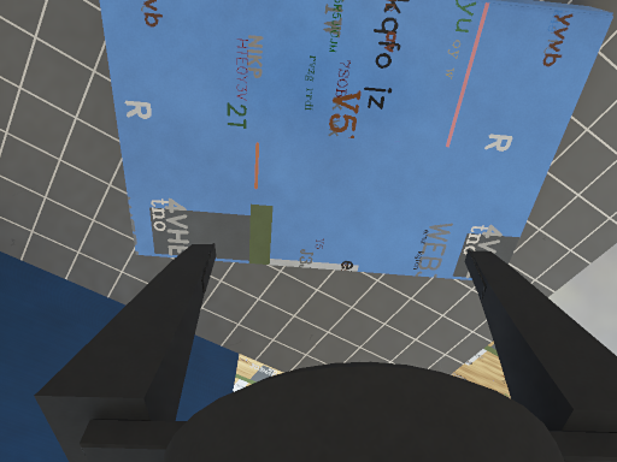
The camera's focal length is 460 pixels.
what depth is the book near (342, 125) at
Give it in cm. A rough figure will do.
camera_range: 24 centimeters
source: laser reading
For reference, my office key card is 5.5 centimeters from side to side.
24 centimeters.
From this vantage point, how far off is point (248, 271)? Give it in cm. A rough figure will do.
32 centimeters.
